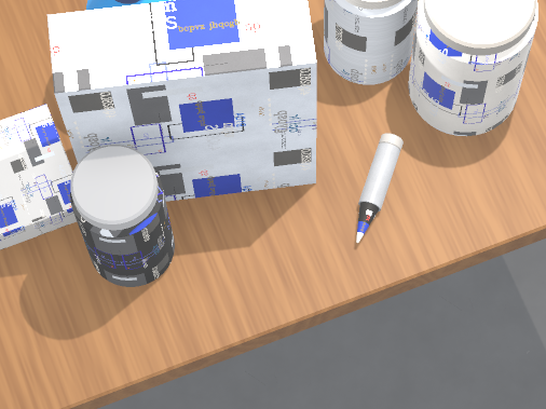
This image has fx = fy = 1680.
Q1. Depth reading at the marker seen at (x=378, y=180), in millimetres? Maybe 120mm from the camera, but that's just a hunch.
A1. 1275

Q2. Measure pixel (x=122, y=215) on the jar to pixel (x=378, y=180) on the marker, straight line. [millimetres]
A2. 224

